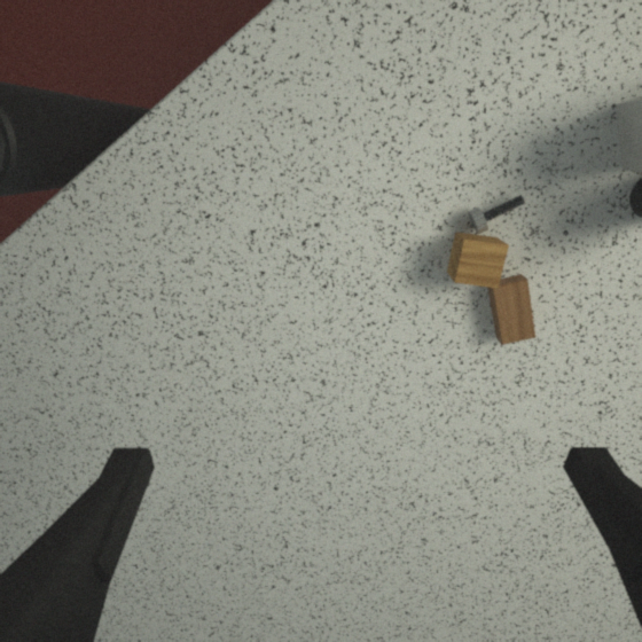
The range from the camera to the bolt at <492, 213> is 14 in.
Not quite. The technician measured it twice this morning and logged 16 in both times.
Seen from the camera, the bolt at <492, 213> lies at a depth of 16 in.
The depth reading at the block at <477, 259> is 16 in.
